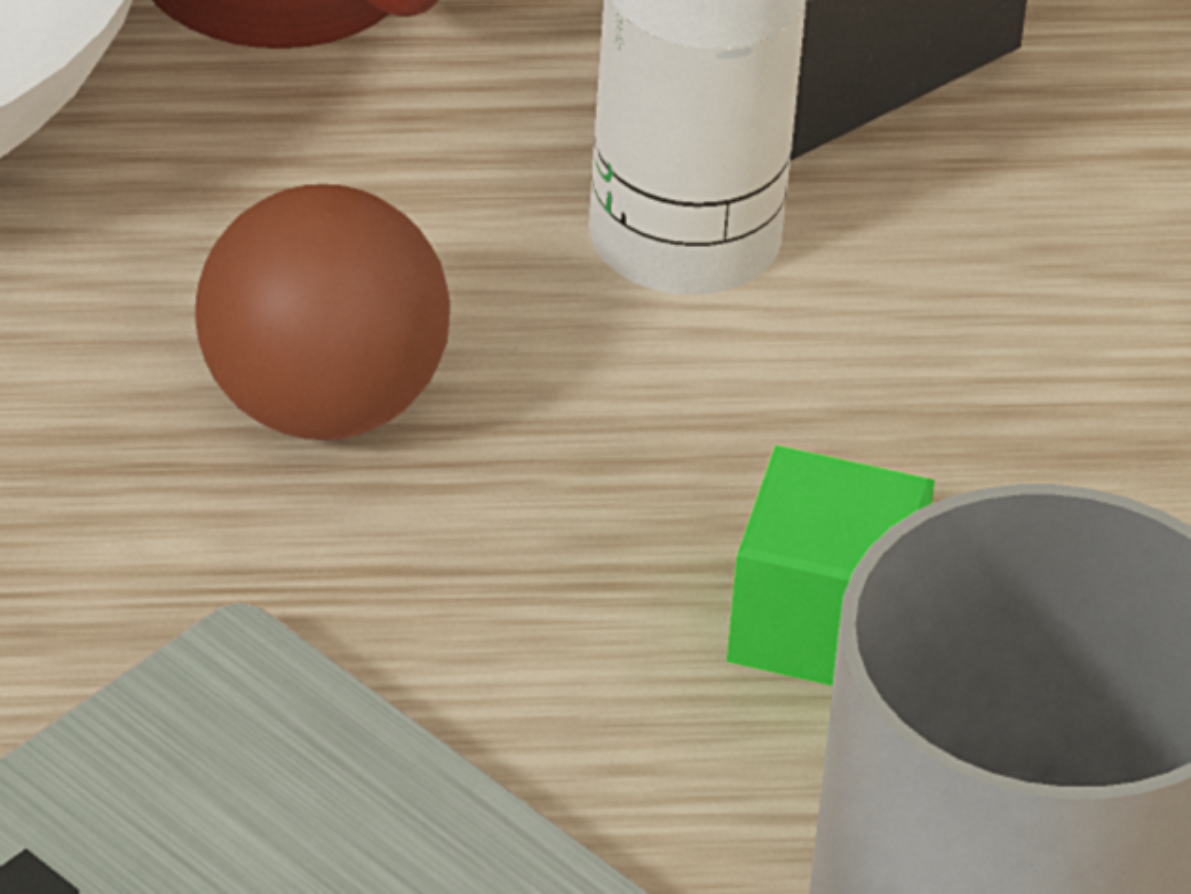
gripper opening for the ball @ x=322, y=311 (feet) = 0.2
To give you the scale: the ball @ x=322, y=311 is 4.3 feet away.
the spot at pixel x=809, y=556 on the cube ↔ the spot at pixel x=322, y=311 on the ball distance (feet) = 0.4
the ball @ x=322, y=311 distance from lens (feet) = 4.3
